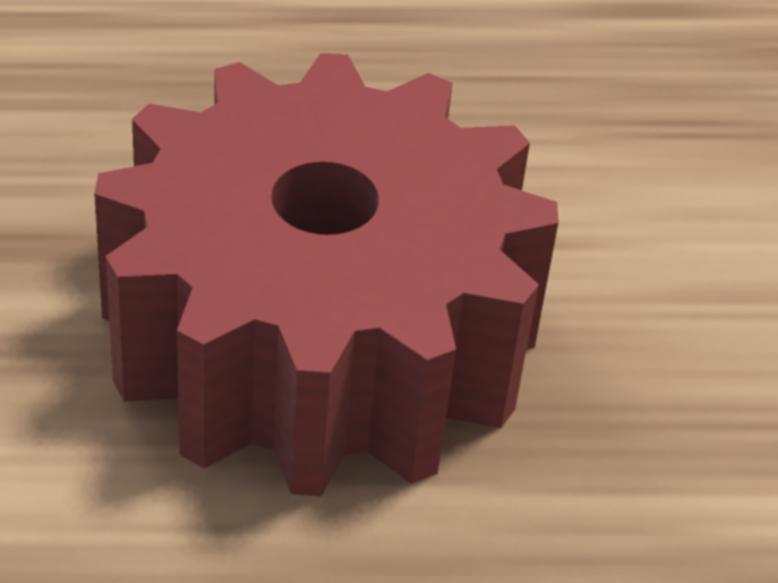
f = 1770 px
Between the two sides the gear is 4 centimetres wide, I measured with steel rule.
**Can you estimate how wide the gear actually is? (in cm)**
4 centimetres

